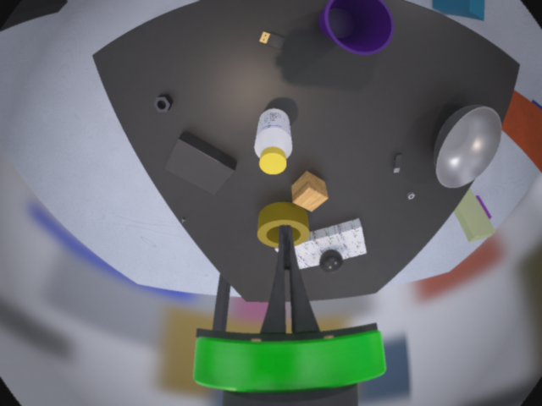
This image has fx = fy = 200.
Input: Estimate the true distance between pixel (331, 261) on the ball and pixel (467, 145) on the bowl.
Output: 17.1 in
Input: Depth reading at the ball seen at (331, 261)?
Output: 18.9 in
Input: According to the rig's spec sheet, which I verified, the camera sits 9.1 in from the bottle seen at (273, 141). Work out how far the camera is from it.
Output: 9.1 in
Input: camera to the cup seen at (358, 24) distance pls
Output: 6.5 in
